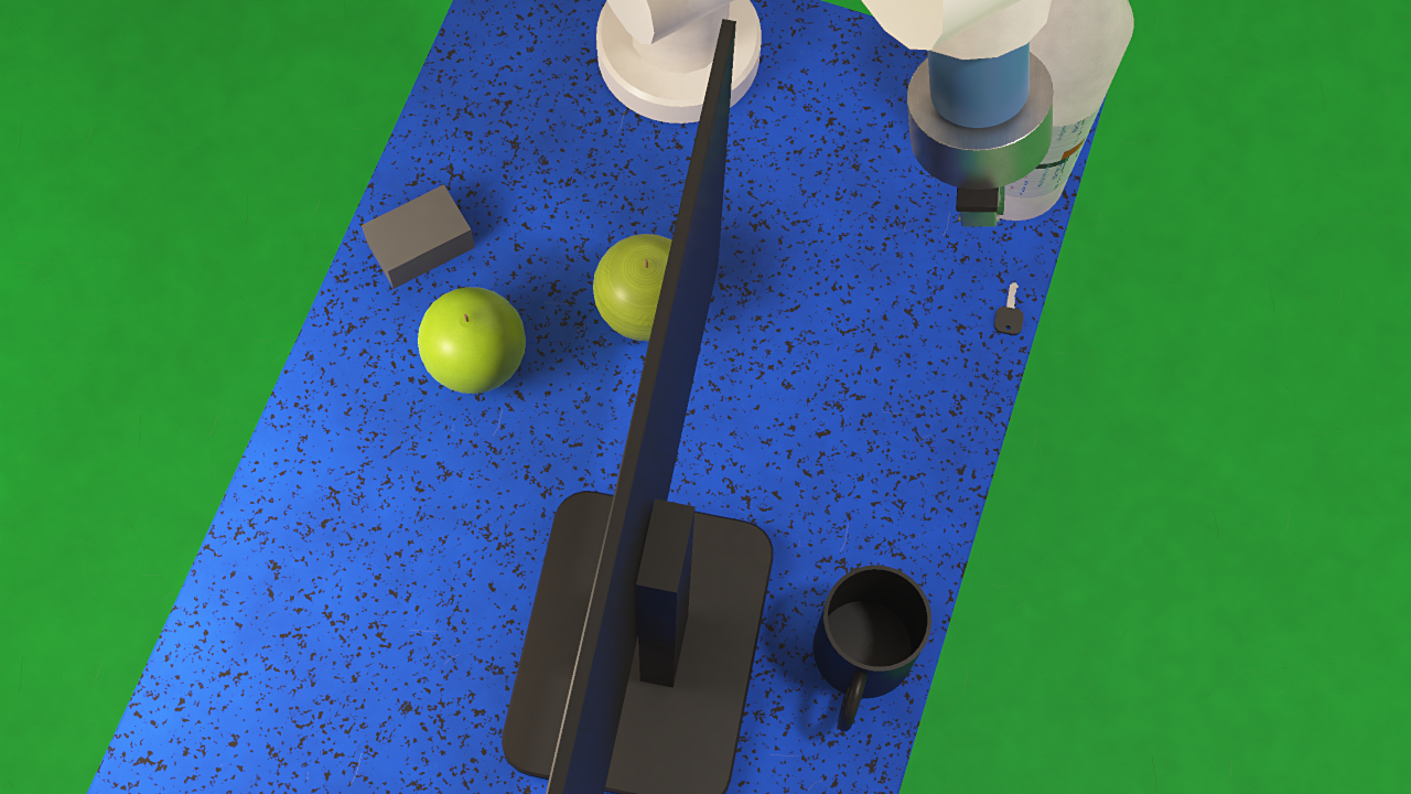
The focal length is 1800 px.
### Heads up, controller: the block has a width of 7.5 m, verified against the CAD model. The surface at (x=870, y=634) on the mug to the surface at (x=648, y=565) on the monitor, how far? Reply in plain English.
About 32.2 cm.

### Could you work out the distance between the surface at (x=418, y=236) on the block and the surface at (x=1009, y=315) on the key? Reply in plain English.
Looks like 47.6 cm.

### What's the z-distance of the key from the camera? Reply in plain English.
Roughly 145 cm from the viewpoint.

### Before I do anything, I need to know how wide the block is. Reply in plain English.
Roughly 7.5 cm. The 7.5 m figure must have the wrong number or unit.

